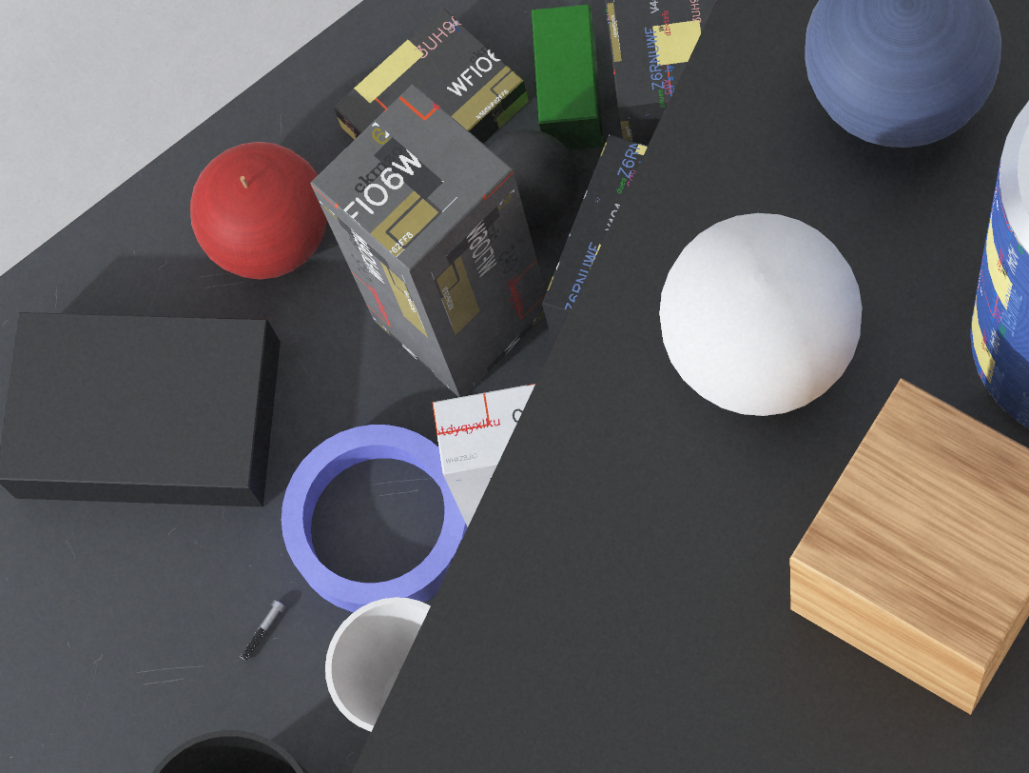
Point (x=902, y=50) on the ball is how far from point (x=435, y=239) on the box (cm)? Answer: 52.4 centimetres.
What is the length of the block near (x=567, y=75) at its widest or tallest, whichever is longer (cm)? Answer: 7.9 centimetres.
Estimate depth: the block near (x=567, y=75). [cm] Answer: 139.6 centimetres.
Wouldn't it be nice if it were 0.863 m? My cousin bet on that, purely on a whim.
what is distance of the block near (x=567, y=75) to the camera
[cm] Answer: 139.6 centimetres.
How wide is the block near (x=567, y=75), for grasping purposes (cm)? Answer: 3.4 centimetres.
